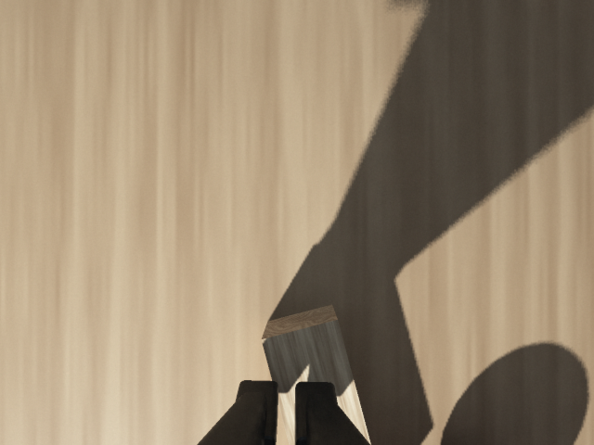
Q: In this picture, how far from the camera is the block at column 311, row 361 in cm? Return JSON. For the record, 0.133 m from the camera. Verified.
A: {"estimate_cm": 13.3}
